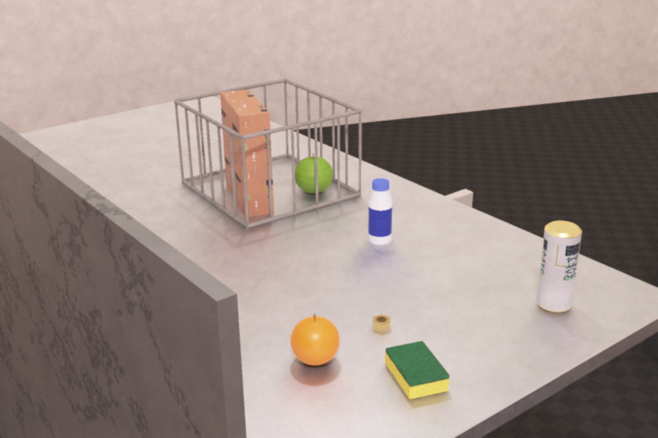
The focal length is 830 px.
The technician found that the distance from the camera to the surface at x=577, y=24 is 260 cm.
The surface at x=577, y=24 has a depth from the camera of 260 cm.
